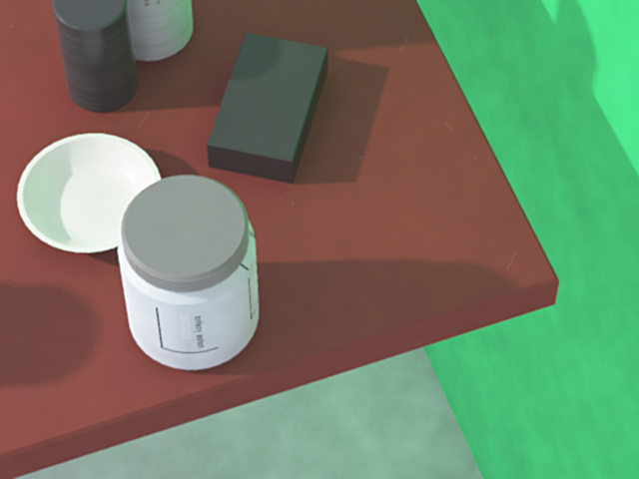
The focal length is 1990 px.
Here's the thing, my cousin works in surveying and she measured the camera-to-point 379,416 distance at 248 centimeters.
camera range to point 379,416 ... 248 centimeters
